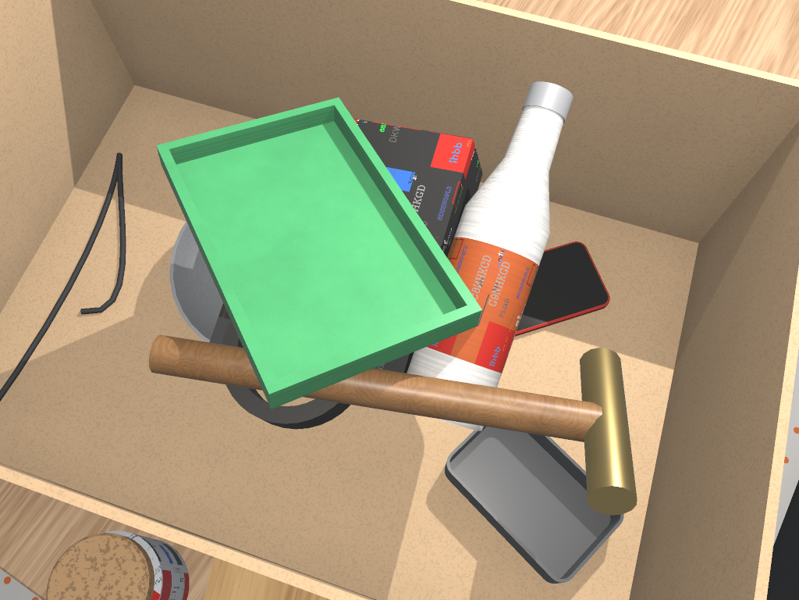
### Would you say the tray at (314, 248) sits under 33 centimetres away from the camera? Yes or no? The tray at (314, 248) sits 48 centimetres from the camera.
no

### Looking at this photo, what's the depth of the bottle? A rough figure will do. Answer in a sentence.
The camera is 46 centimetres from the bottle.

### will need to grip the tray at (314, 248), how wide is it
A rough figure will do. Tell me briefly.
14 centimetres

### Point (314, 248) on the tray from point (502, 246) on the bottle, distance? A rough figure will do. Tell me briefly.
12 centimetres

